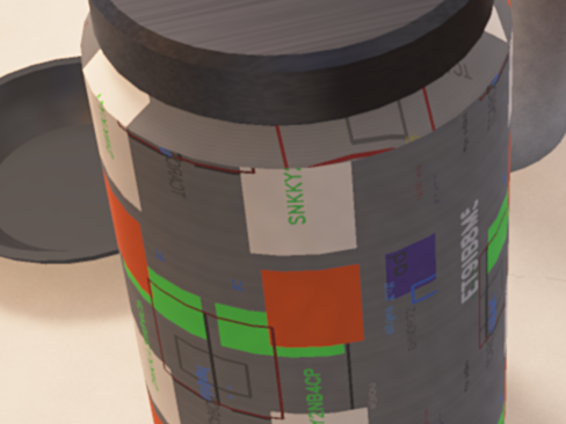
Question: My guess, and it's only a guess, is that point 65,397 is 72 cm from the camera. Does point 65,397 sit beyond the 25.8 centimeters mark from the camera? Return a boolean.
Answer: True

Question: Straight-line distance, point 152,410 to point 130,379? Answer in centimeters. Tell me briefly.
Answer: The straight-line distance between point 152,410 and point 130,379 is 3.7 centimeters.

